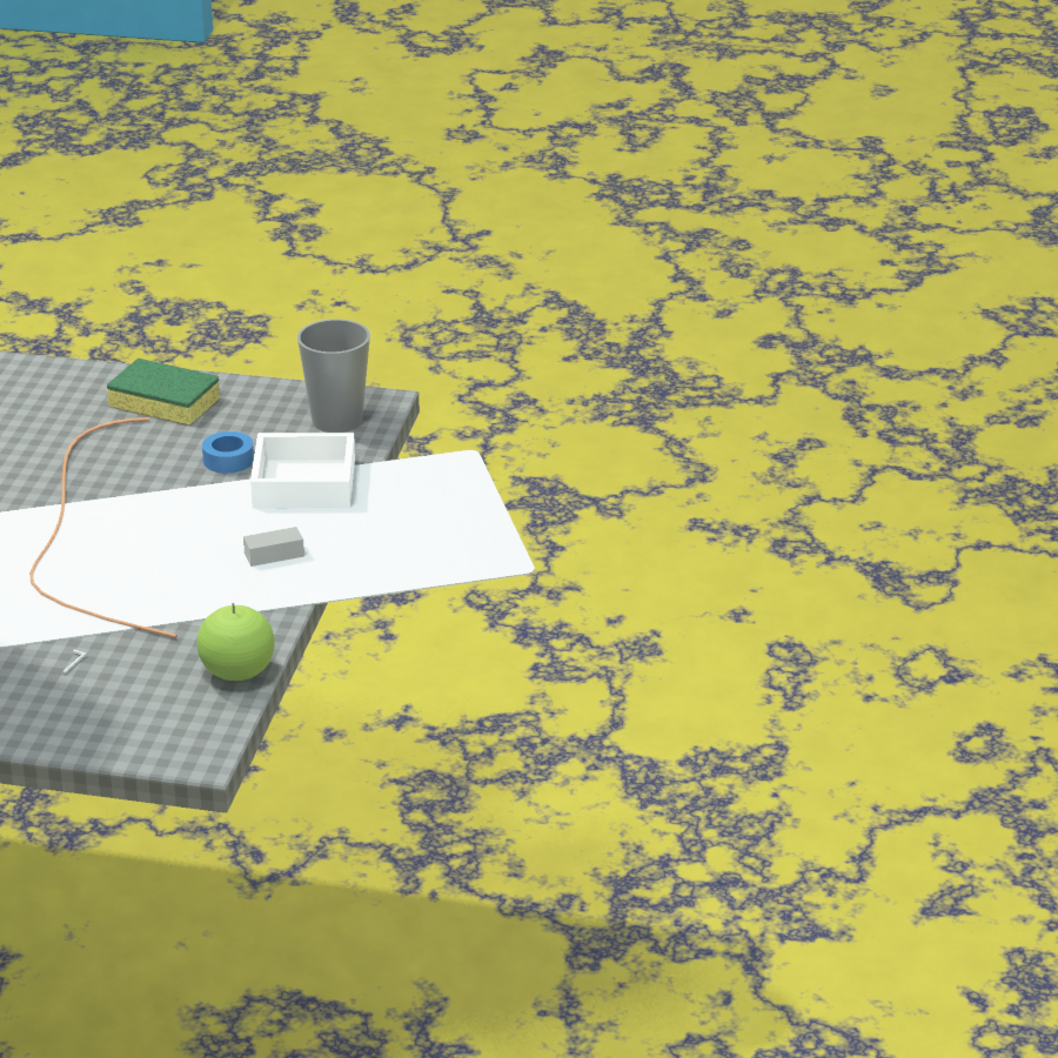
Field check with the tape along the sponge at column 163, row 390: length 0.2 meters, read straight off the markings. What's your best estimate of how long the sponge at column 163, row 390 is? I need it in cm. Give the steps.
True size ~ 20.0 cm, as given
Answer: 20.0 cm
